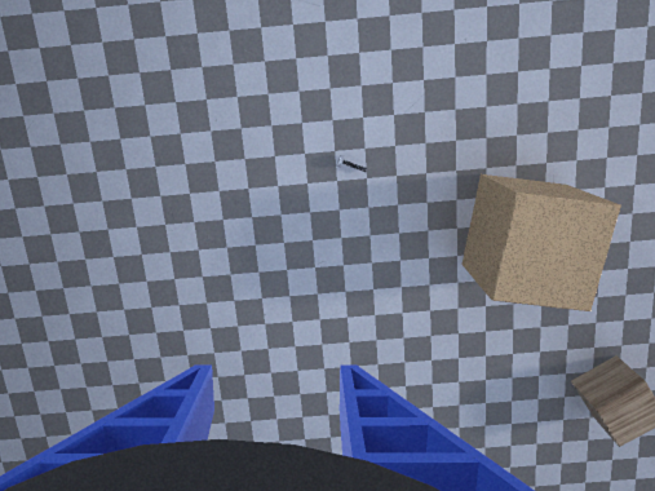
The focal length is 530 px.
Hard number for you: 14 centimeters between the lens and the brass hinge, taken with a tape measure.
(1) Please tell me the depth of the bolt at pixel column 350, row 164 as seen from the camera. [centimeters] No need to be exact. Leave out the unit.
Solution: 41
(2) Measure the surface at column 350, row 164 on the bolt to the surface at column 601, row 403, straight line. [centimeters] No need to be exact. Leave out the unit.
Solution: 28
